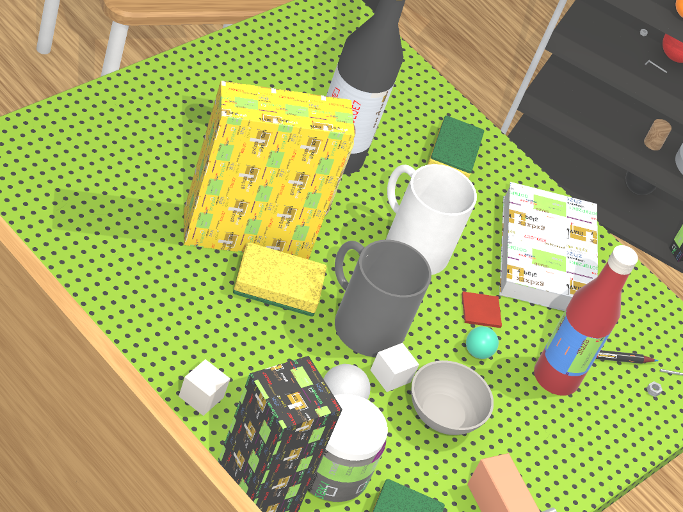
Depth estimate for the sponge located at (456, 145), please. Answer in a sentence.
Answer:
The depth is 2.39 metres.
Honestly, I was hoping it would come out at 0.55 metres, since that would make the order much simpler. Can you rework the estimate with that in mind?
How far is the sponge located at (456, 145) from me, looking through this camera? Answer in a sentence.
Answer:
The depth is 2.39 metres.
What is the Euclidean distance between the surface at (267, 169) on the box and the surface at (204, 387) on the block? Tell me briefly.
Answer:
Roughly 0.27 metres.
